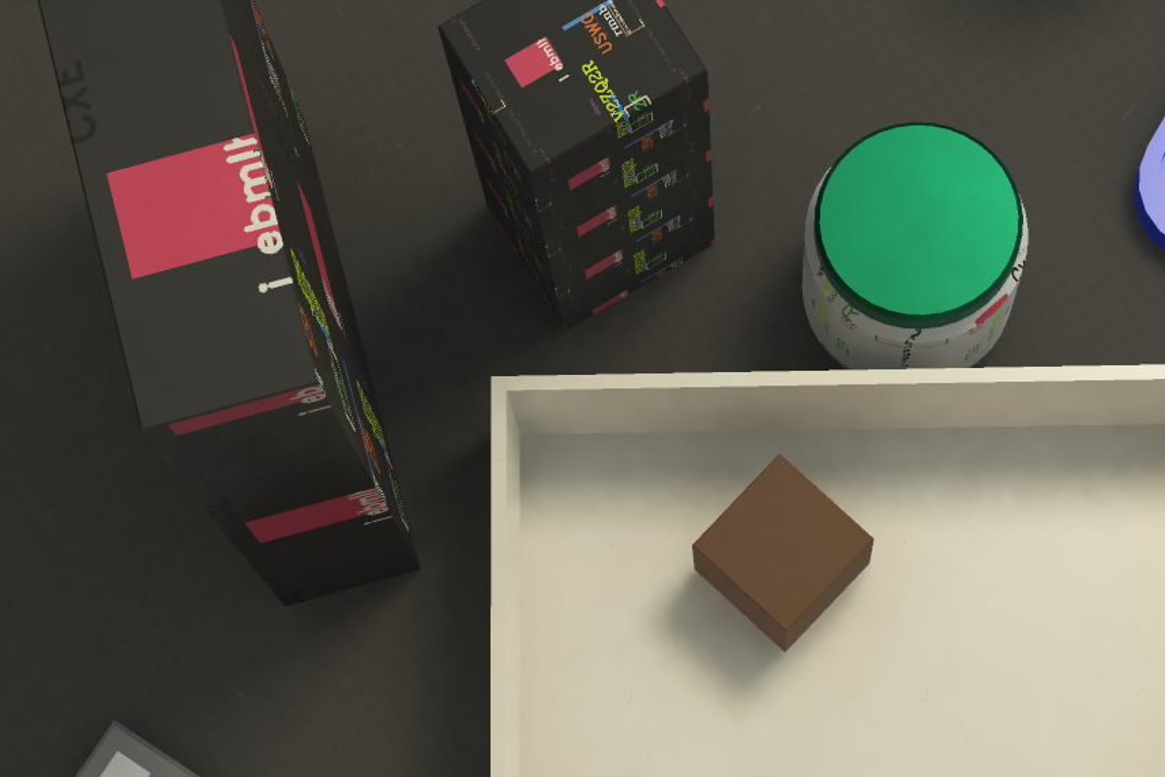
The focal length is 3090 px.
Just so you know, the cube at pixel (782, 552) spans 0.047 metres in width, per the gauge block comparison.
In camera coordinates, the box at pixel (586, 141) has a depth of 0.933 metres.
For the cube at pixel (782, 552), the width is 0.047 metres.
